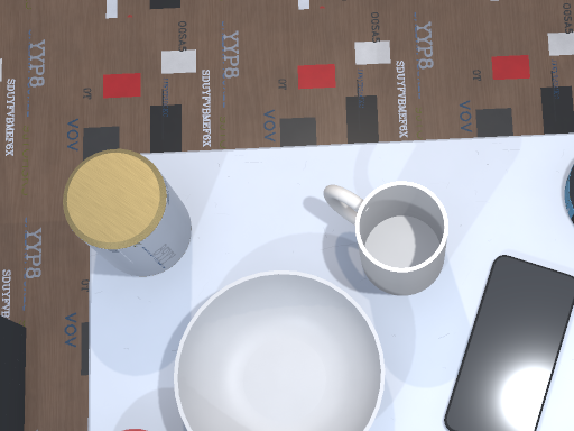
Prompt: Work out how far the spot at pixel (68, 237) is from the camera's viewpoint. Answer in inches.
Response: 76.6 inches.

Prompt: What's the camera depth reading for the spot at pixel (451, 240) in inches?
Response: Roughly 38 inches.

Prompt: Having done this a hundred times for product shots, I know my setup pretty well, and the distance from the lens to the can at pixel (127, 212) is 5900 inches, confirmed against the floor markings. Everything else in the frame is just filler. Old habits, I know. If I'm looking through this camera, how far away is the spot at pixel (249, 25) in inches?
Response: 78.8 inches.

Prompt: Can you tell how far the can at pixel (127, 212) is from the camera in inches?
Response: That 5900 inches doesn't fit this picture. I'd estimate 34.7 inches.

